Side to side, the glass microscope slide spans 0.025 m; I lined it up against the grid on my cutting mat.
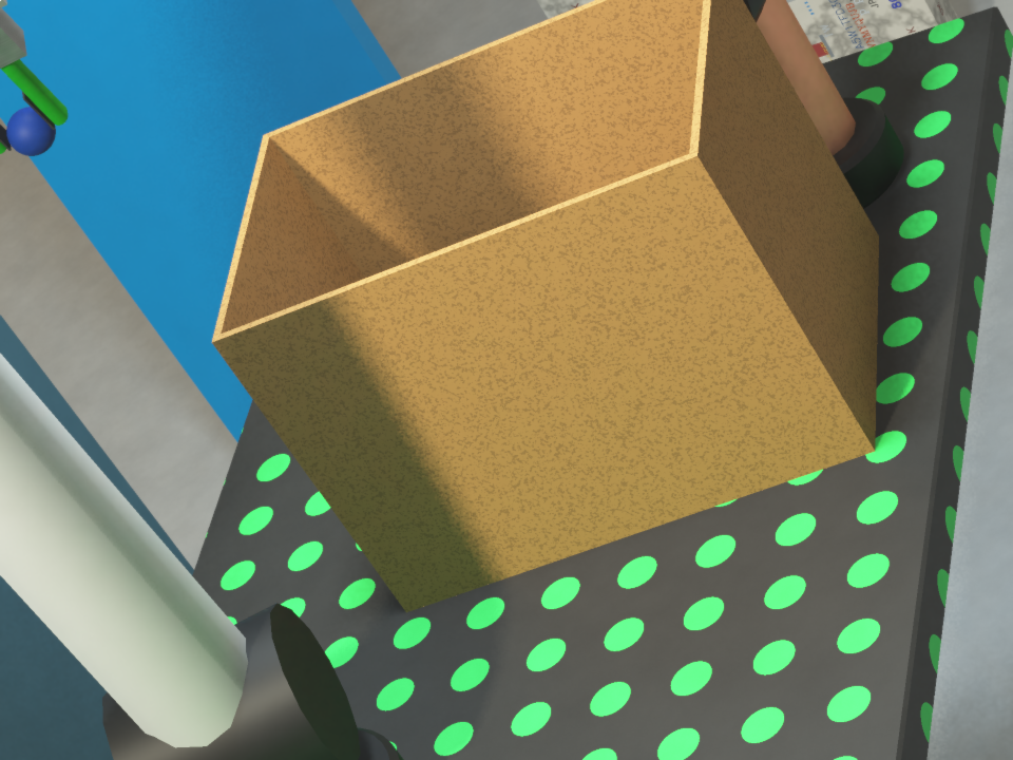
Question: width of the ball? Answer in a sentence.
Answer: It's about 0.03 m across.

